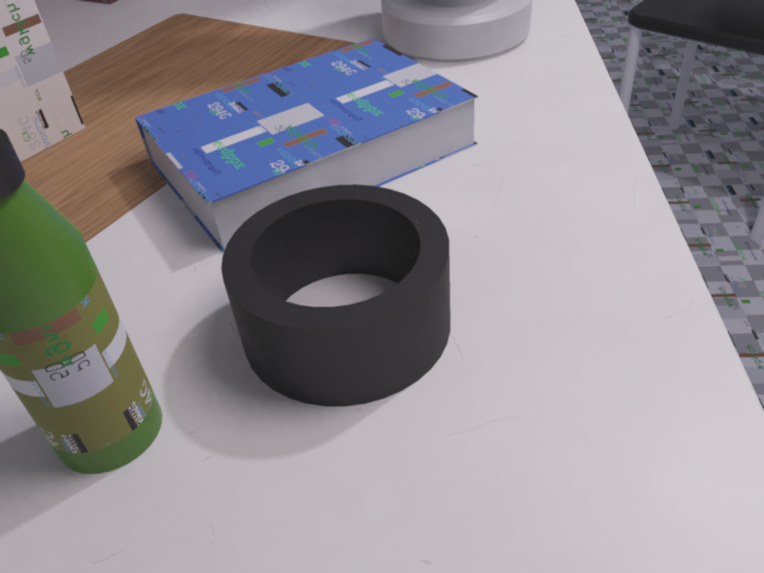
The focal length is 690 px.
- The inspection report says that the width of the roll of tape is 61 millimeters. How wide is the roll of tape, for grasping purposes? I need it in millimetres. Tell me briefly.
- 61 millimeters wide.
